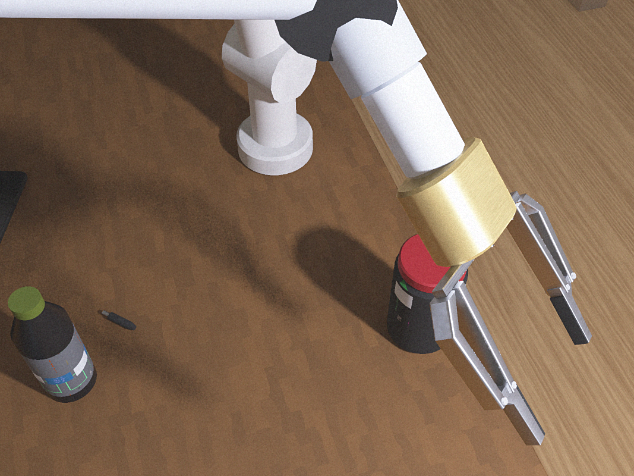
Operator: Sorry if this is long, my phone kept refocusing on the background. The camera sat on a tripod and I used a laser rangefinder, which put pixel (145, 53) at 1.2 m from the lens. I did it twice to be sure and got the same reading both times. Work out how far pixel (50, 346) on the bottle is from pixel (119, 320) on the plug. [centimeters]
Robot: 14.6 centimetres
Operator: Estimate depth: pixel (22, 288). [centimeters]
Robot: 70.1 centimetres
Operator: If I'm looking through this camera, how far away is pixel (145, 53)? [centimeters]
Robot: 120 centimetres
